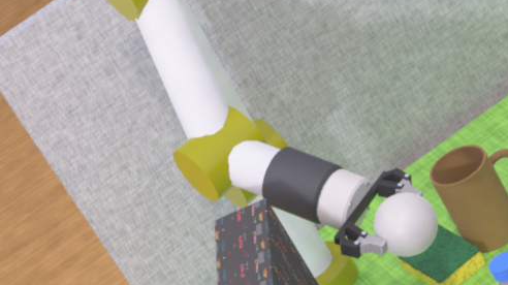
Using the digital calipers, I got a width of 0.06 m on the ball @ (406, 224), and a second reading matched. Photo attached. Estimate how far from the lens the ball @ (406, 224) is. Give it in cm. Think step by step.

Actual size = 6.0 cm (from the question)
Edge pixels: (386, 240), (430, 205)
Size in the image = √((430 - 386)² + (240 - 205)²) = 56 px
Focal length ≈ 2300 px
Depth = focal length · actual size / size in the image = 2300 · 6.0 / 56 = 246.4 cm
